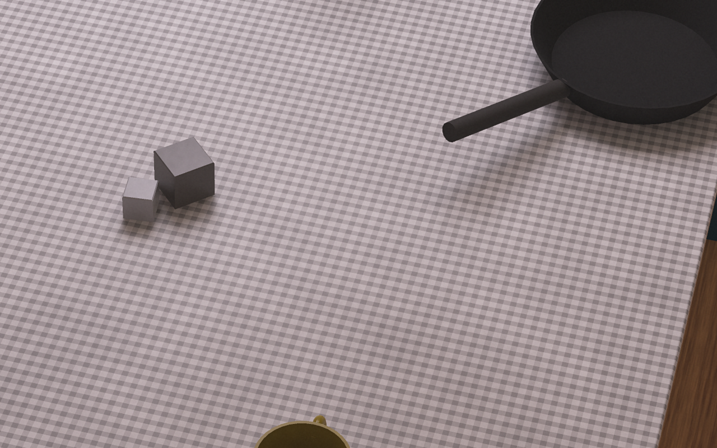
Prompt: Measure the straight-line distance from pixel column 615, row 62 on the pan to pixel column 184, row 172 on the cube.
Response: ~53 cm.

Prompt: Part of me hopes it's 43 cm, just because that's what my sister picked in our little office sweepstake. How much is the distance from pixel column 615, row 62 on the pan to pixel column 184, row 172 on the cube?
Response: ~53 cm.

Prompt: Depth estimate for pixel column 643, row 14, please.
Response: ~285 cm.

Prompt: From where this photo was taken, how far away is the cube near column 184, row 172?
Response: ~257 cm.

